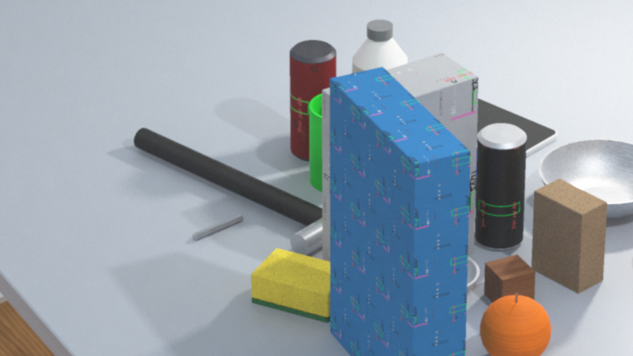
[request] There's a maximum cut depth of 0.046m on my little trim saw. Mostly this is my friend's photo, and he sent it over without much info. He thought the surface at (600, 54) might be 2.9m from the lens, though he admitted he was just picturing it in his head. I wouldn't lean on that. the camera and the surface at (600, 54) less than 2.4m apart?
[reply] No
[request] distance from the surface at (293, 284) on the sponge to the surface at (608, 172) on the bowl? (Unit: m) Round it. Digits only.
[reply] 0.4
